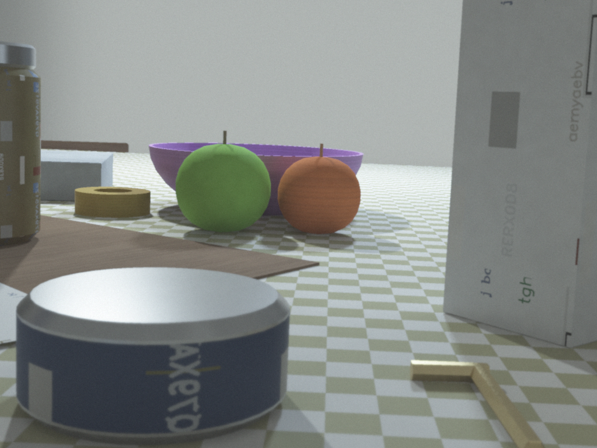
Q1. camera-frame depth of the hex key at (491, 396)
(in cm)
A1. roughly 26.5 cm

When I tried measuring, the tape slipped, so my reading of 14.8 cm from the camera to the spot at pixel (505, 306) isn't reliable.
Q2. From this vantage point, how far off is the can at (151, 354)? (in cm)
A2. roughly 22.2 cm

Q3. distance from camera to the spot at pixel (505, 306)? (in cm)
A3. roughly 36.5 cm

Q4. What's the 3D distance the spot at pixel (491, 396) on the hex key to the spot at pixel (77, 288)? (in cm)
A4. roughly 13.7 cm

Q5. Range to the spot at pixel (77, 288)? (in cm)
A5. roughly 26.3 cm

